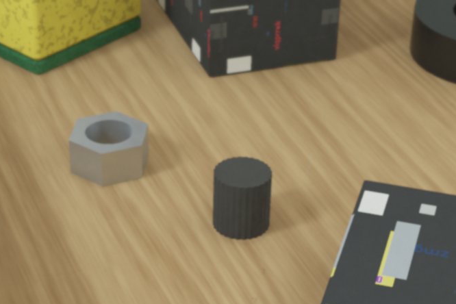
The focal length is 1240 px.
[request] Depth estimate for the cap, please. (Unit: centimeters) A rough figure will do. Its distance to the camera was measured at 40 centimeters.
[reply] 40 centimeters
